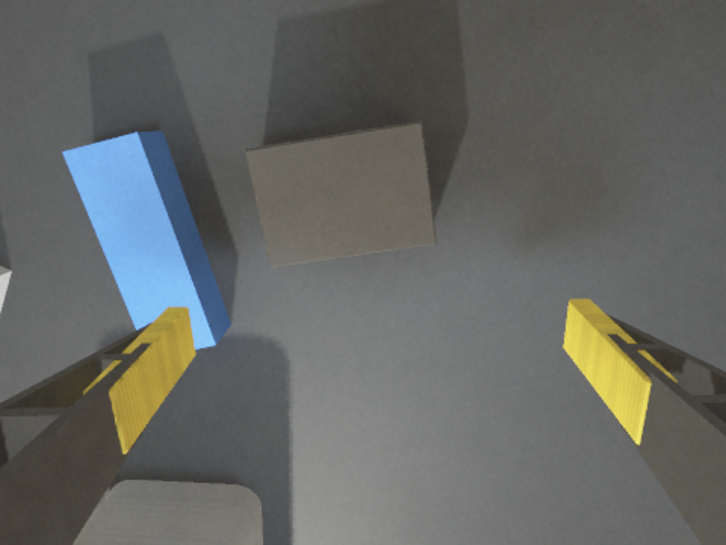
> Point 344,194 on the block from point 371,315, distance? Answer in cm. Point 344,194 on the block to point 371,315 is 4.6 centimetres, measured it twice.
4.6
